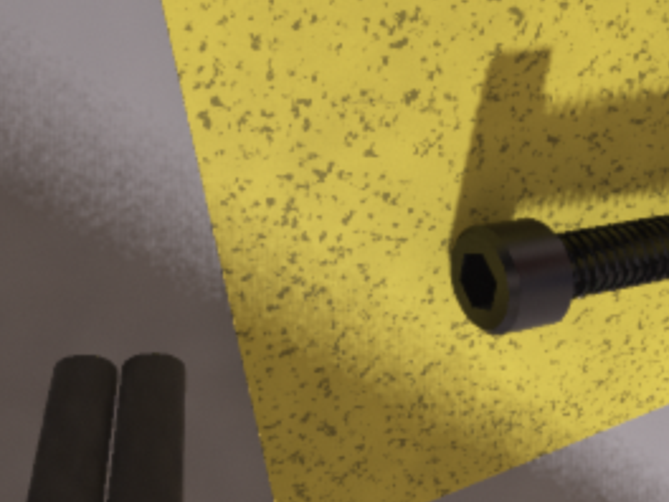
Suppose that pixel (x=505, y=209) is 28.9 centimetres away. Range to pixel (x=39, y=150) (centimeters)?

19.9

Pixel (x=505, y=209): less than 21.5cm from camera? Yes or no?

No.

